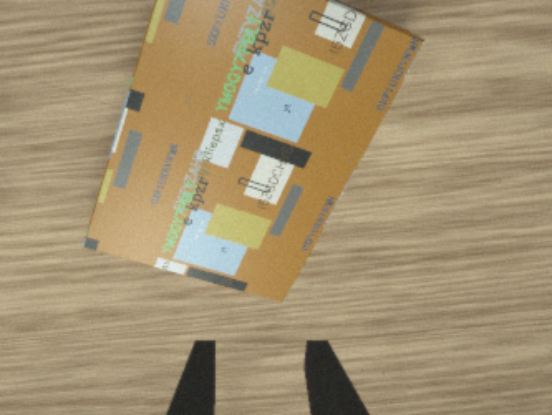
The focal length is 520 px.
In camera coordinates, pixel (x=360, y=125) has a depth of 242 millimeters.
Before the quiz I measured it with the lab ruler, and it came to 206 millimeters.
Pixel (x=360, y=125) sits 206 millimeters from the camera.
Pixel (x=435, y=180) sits 247 millimeters from the camera.
